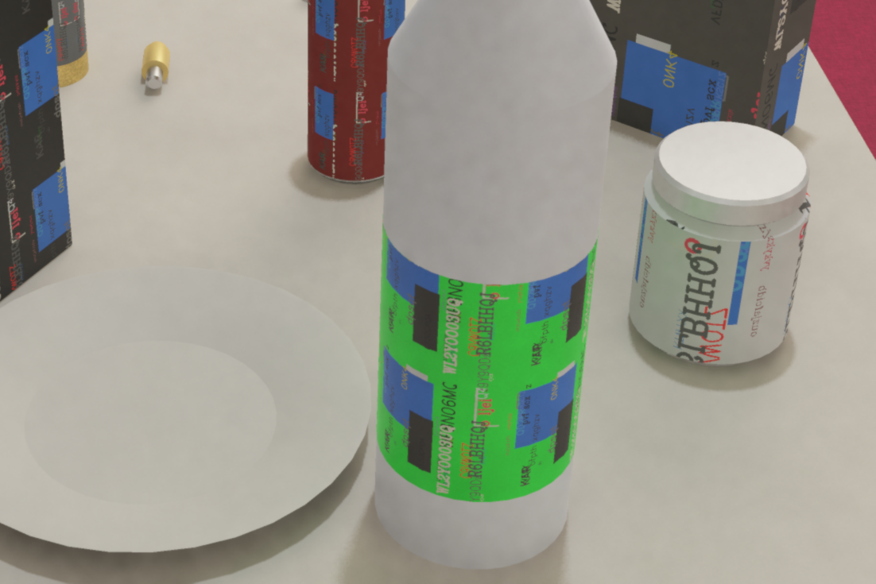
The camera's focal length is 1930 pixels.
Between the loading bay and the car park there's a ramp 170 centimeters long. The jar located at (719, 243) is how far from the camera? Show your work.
Actual span ≈ 12.0 cm
Edges: (699, 364), (739, 123)
Apparent span = sqrt((739 - 699)^2 + (364 - 123)^2) = 244 px
Depth = focal length * actual span / apparent span = 1930 * 12.0 / 244 = 94.9 cm
